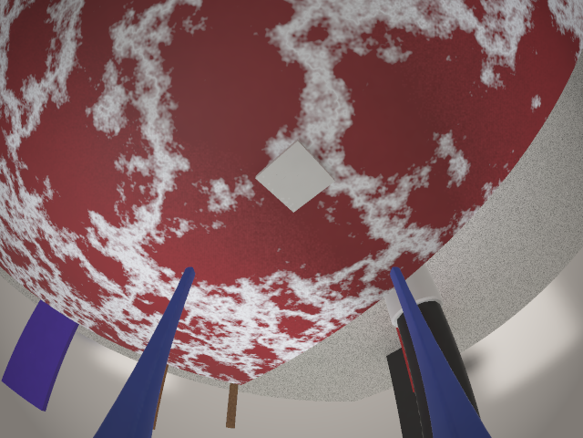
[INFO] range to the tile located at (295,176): 7.9 inches.
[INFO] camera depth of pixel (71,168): 7.4 inches.
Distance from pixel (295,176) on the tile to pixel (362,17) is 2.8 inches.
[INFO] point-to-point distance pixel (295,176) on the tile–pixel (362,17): 2.8 inches.
